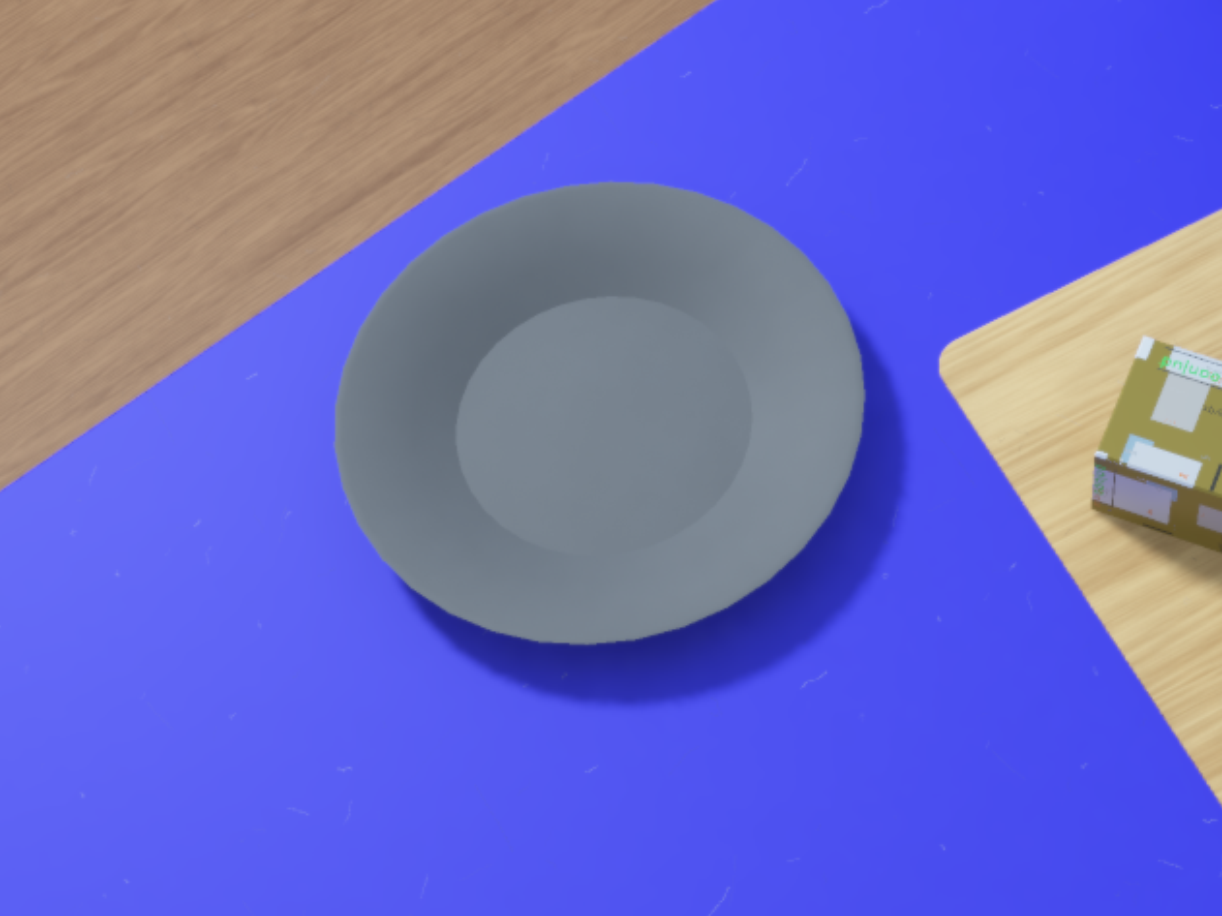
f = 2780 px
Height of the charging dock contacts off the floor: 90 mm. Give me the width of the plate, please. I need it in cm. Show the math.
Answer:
Distance from the camera: about 92.9 cm
Opposite edges: (342, 477), (857, 348)
Apparent span = sqrt((857 - 342)^2 + (477 - 348)^2) = 531 px
Physical span = distance from the camera * apparent span / focal length = 92.9 * 531 / 2780 = 17.7 cm
